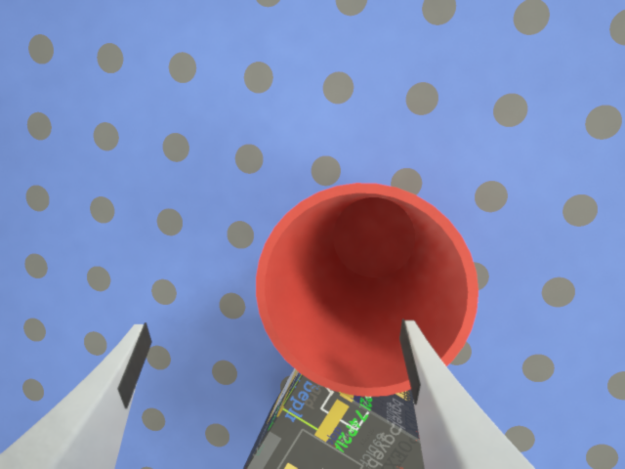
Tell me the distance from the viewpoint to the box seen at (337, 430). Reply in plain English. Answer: 188 mm, roughly.
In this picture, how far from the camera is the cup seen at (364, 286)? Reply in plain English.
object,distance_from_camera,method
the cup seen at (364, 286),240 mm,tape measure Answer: The depth is 240 mm.
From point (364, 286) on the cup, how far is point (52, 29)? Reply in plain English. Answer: I get 234 mm.
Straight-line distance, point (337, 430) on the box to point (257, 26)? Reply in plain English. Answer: I get 208 mm.
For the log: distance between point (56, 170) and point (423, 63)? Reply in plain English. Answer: Straight line: 226 mm.
